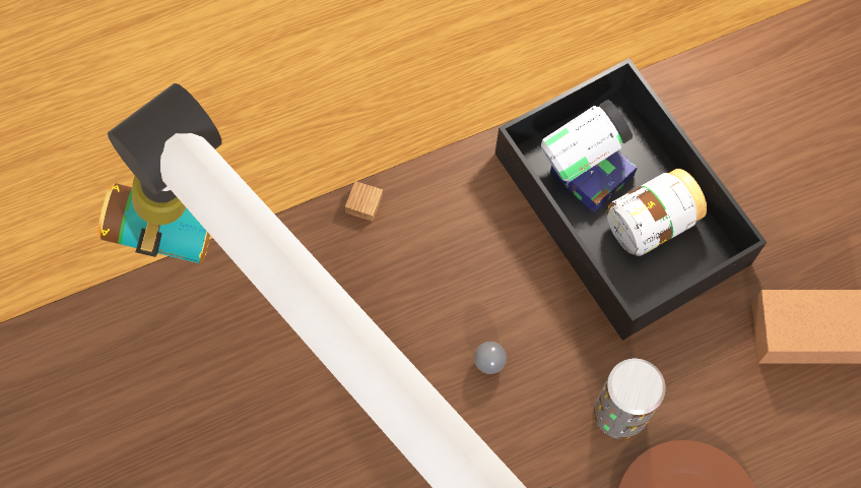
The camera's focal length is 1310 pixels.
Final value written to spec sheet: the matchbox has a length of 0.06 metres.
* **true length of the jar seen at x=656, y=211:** 0.12 metres
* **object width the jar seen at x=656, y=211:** 0.08 metres
